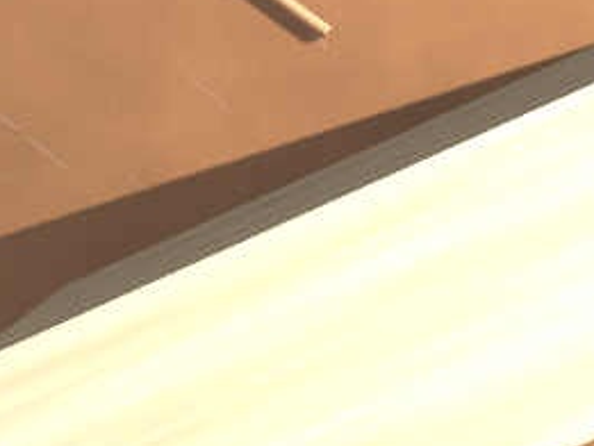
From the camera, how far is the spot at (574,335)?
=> The spot at (574,335) sits about 19.8 cm away.
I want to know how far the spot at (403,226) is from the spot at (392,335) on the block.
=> Around 1.8 cm, point to point.
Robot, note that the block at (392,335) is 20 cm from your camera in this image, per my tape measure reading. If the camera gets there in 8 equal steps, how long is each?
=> It works out to 2.5 cm.
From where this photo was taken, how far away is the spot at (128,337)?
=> 20.3 cm from the camera.
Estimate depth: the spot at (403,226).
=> It's 19.7 cm away.
